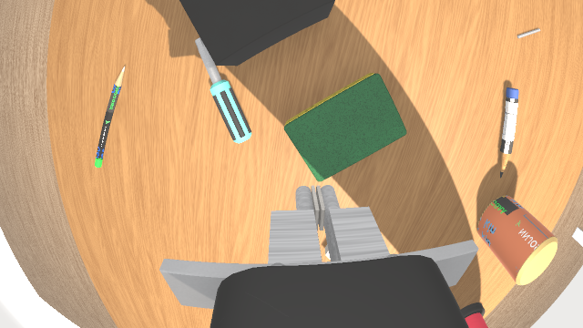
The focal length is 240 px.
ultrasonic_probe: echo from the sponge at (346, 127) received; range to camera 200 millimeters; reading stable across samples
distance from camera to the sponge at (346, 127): 200 millimeters
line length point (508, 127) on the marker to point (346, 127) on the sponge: 200 millimeters
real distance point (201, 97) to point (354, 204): 194 millimeters
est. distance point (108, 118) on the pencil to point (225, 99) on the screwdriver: 157 millimeters
